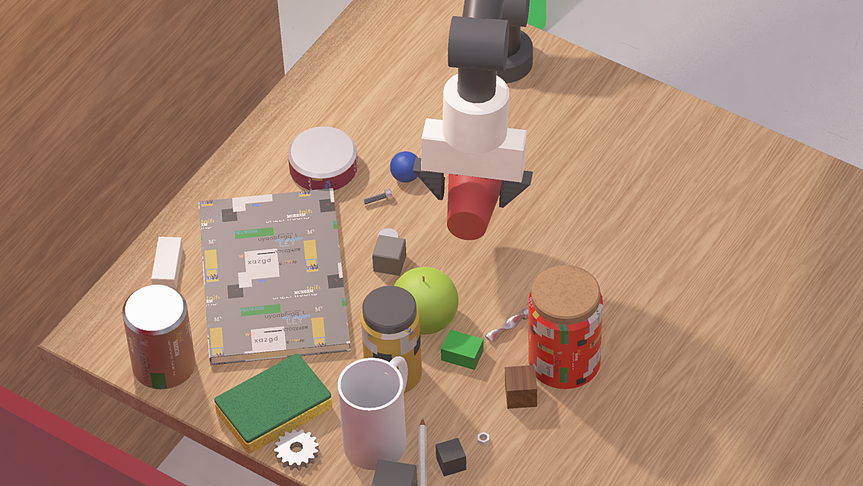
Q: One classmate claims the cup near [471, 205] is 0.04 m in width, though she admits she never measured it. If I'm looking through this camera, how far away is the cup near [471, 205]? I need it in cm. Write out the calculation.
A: Real size ≈ 5.4 cm
Edges: (447, 205), (493, 211)
Apparent size = √((493 − 447)² + (211 − 205)²) = 46 px
Focal length ≈ 2690 px
Distance from the camera = focal length × real size ÷ apparent size = 2690 × 5.4 ÷ 46 = 315.8 cm
